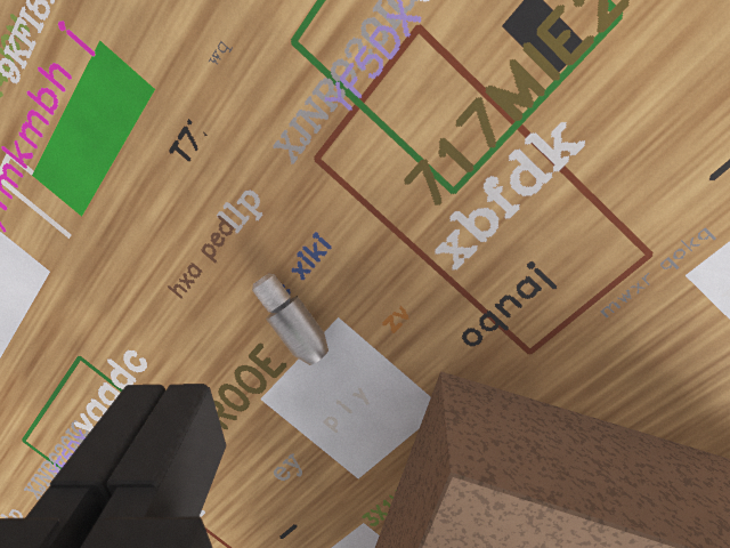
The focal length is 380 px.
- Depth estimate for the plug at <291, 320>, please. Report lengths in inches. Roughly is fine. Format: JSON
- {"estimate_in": 6}
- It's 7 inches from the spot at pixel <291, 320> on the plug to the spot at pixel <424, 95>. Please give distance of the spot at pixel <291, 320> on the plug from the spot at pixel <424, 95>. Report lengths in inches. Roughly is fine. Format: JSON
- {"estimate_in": 7}
